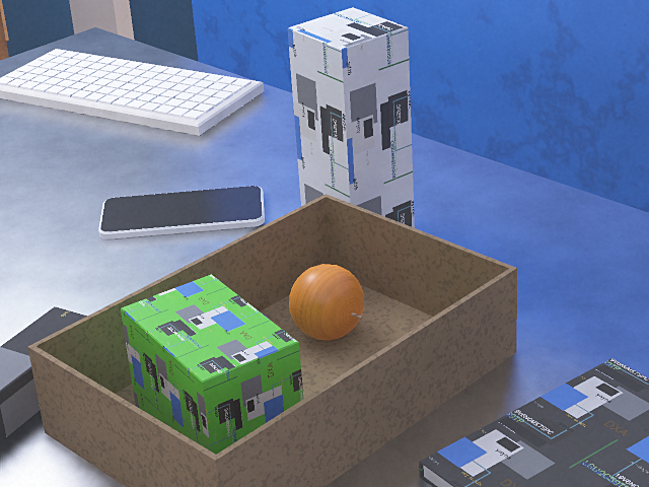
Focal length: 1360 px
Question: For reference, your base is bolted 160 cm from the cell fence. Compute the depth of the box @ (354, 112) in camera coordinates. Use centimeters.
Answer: ~111.3 cm

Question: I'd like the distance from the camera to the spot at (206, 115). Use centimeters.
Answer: ~145.5 cm

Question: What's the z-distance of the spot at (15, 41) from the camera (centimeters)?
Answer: ~349.2 cm

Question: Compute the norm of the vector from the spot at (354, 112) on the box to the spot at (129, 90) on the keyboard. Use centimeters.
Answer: ~48.3 cm

